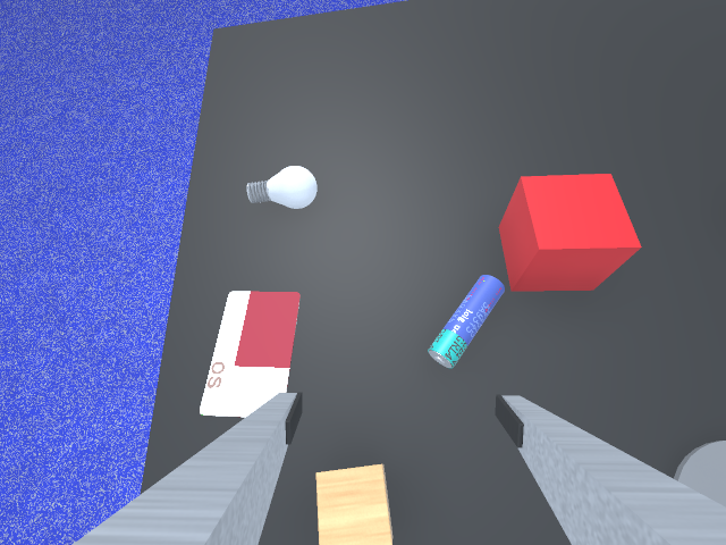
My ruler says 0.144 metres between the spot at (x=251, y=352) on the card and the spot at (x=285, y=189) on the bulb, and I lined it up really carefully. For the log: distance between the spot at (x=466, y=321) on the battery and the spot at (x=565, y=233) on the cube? About 0.089 metres
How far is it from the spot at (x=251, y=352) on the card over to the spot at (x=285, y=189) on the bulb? 0.144 metres
